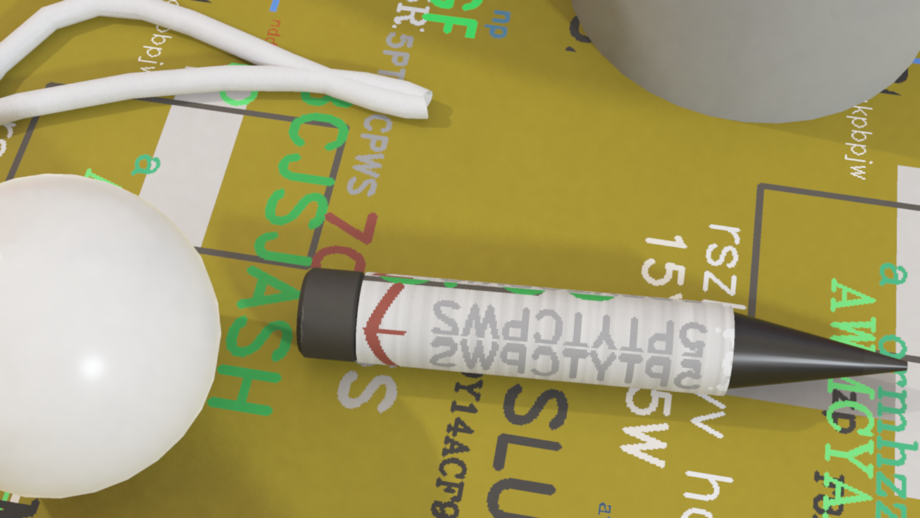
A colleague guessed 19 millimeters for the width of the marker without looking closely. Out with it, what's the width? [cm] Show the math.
Depth ≈ 25.1 cm
Endpoints: (598, 384), (606, 293)
Size in pixels = √((606 − 598)² + (384 − 293)²) = 91 px
Focal length ≈ 1320 px
True size = depth × size in pixels / focal length = 25.1 × 91 / 1320 = 1.7 cm
